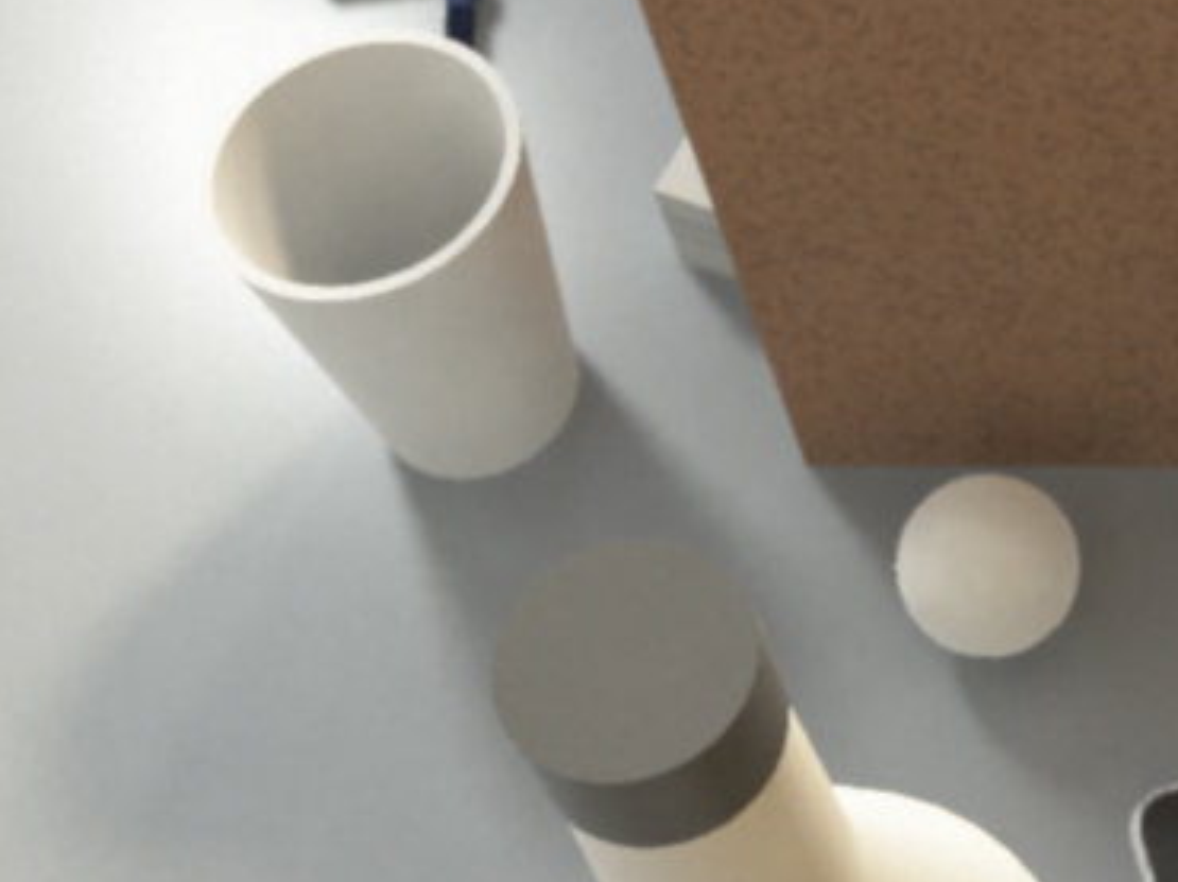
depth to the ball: 24.6 inches.
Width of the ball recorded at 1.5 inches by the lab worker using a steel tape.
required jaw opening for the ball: 1.5 inches.
